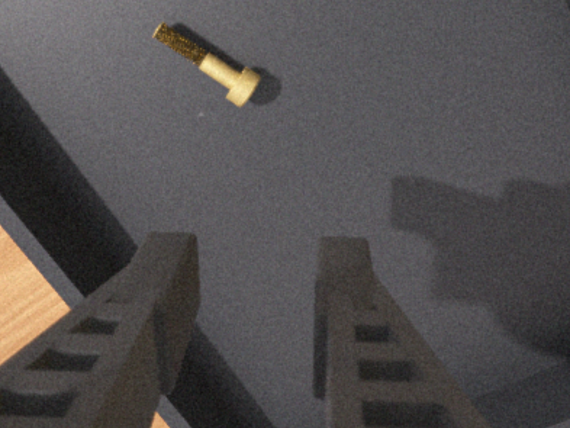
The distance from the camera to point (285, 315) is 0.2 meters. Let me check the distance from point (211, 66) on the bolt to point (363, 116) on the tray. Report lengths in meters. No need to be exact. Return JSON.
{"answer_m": 0.04}

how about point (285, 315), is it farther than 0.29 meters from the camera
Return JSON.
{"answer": false}

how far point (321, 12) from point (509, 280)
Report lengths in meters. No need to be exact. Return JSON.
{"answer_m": 0.1}

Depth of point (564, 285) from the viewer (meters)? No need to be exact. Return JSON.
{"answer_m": 0.19}

